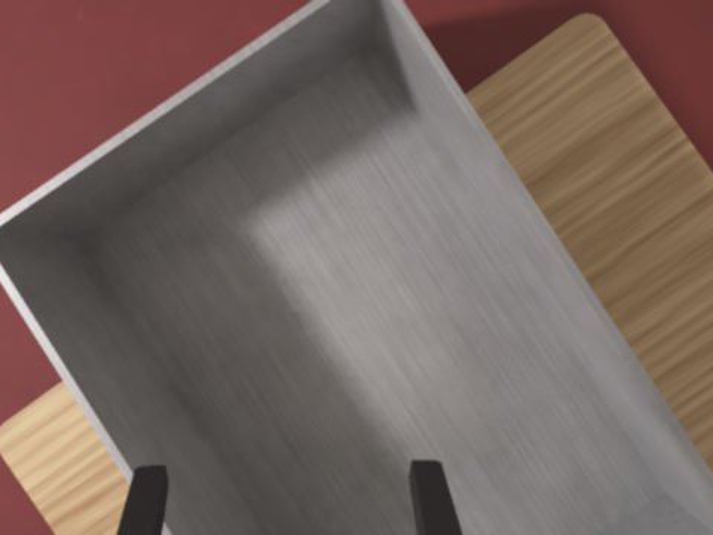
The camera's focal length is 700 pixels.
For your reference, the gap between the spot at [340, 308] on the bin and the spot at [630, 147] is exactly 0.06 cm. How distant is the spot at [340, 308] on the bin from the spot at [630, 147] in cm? Roughly 12.6 cm. The 0.06 cm figure must have the wrong number or unit.
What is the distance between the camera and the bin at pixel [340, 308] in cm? 27.1 cm
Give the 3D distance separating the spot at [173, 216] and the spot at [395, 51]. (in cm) 10.7 cm
